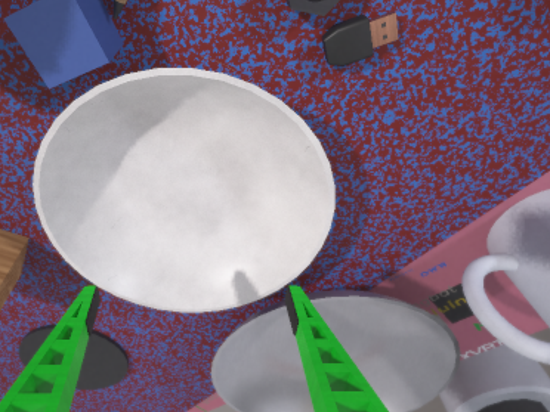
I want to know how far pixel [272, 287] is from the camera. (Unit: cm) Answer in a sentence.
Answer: It's about 24.1 centimeters away.
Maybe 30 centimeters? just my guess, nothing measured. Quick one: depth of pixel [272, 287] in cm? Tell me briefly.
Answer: Approximately 24.1 centimeters.
